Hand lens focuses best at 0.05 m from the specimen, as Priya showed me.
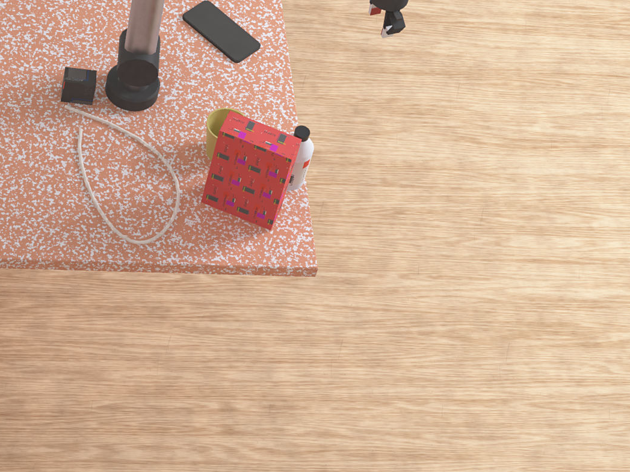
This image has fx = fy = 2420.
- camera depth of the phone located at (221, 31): 4.9 m
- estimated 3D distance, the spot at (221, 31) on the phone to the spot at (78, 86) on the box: 0.37 m
